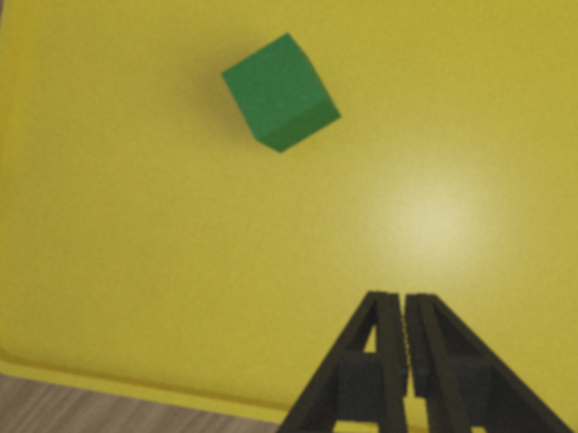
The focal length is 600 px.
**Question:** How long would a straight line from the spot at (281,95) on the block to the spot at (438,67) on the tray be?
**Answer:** 5.9cm

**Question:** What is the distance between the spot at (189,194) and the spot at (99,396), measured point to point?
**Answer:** 8.4cm

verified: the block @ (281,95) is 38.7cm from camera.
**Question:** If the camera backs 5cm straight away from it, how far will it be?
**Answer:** 43.7cm

